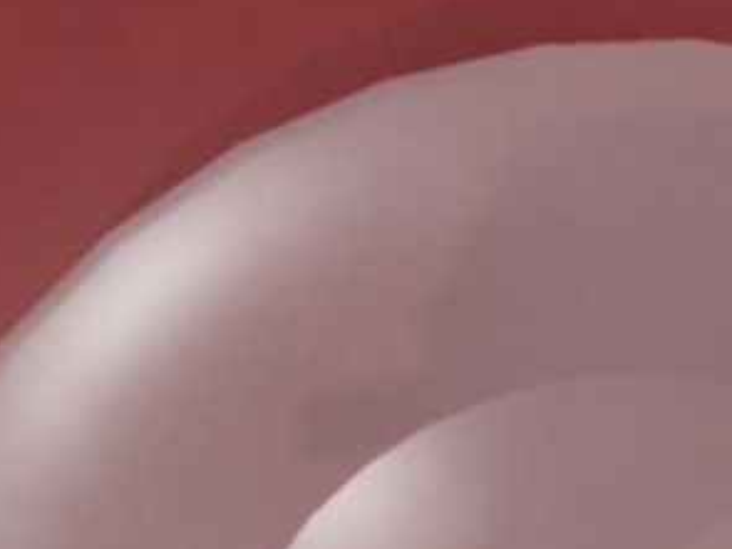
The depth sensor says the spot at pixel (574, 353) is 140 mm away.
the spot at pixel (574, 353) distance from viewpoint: 140 mm
